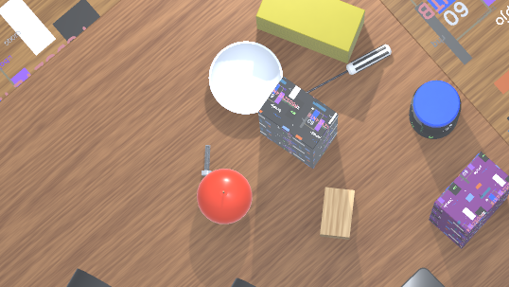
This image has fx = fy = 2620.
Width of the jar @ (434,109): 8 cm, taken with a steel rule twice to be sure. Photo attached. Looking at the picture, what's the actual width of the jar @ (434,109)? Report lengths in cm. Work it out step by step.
True size = 8.0 cm (your figure)
So the width is 8.0 cm.
